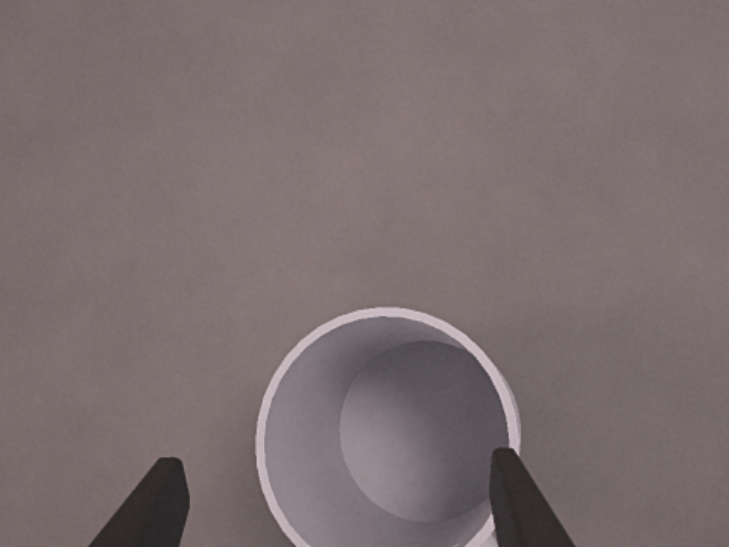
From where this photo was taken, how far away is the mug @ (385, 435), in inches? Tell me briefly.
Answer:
Approximately 11.6 in.
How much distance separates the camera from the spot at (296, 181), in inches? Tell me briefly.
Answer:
13.2 in or so.
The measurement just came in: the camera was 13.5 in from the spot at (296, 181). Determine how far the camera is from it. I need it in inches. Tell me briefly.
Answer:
From what you told me, 13.5 in.
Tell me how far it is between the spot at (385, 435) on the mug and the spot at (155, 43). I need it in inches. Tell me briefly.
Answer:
Straight line: 10.3 in.
